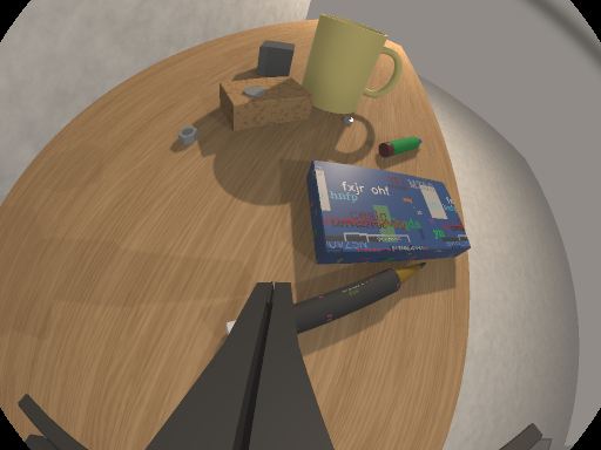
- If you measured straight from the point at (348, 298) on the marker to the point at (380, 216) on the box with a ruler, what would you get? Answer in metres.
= 0.061
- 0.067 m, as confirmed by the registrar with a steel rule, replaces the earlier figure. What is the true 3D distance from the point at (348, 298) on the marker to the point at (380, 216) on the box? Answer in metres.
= 0.067
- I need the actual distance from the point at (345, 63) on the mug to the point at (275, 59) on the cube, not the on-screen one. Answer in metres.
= 0.128
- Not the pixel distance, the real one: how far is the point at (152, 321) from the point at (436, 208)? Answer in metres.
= 0.244
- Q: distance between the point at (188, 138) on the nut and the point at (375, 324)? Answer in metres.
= 0.225
